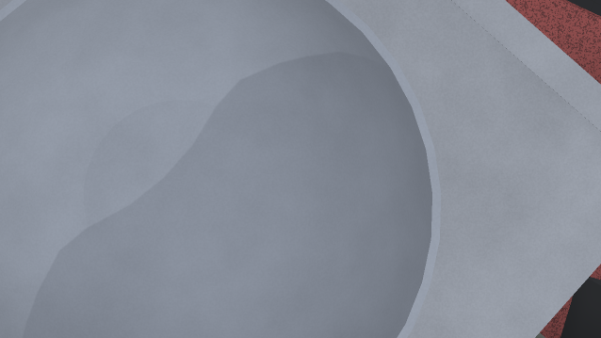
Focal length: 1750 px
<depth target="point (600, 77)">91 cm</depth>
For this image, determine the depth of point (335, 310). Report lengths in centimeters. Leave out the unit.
50
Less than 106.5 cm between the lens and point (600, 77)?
yes
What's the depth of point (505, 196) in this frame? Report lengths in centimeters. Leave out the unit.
52.2
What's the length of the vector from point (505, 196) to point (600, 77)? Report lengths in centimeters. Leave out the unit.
40.3
